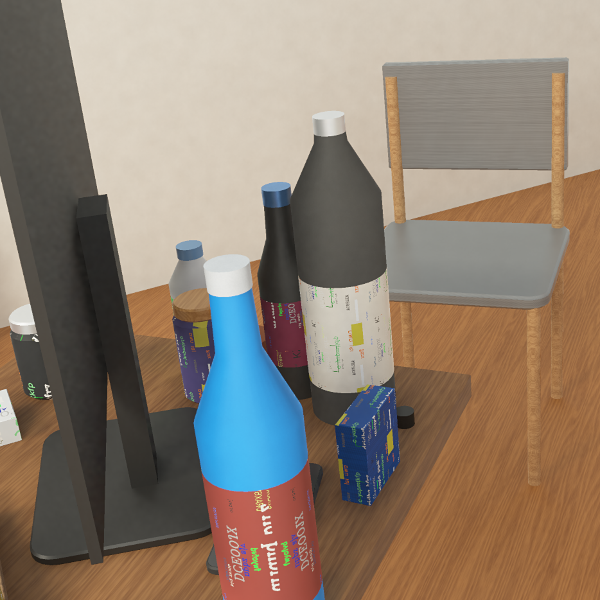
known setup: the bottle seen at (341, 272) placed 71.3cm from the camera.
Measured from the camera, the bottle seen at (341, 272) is 71.3cm away.
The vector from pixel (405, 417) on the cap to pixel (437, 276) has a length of 89.5cm.
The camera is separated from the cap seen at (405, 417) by 75.2cm.
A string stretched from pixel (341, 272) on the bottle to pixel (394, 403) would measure 10cm.
